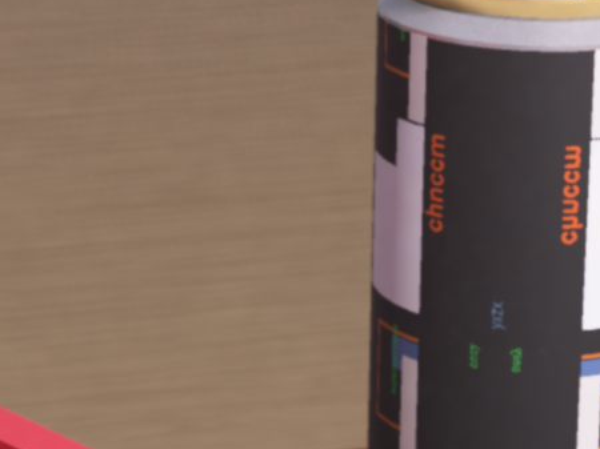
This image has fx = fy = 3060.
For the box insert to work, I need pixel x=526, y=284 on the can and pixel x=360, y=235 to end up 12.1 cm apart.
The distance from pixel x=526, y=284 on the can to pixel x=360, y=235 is 238.9 cm.
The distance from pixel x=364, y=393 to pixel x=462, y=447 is 196.1 cm.
